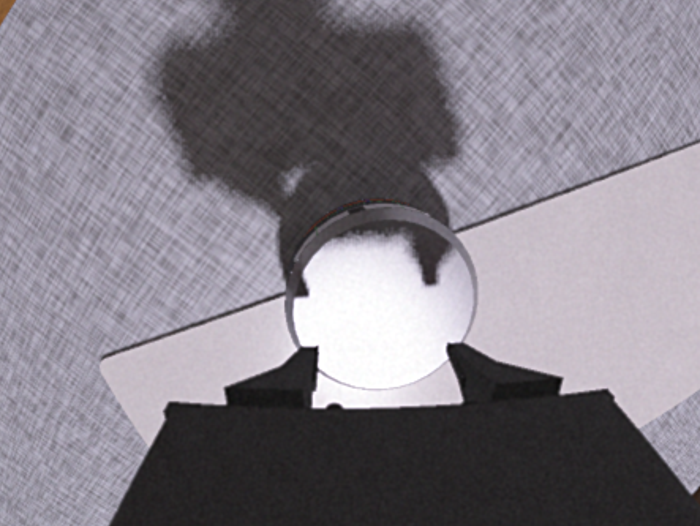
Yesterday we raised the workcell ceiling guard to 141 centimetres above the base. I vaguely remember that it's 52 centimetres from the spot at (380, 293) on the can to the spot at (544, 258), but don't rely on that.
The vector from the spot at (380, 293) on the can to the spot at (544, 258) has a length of 10 centimetres.
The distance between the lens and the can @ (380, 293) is 18 centimetres.
